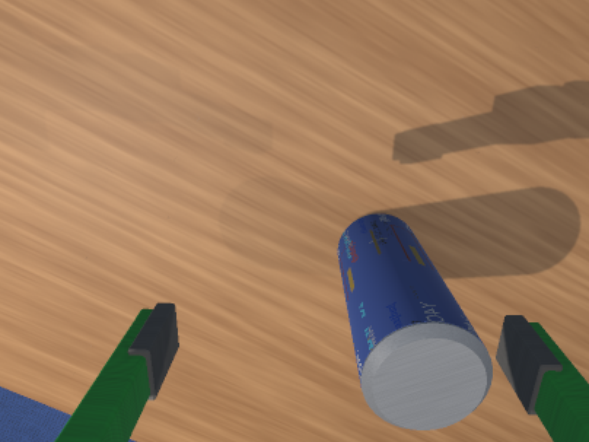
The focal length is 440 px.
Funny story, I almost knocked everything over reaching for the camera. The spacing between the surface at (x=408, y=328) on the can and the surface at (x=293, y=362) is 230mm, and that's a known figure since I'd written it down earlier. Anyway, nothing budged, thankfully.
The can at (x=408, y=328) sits 211mm from the camera.
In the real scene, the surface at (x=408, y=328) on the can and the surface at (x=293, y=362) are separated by 230mm, point to point.
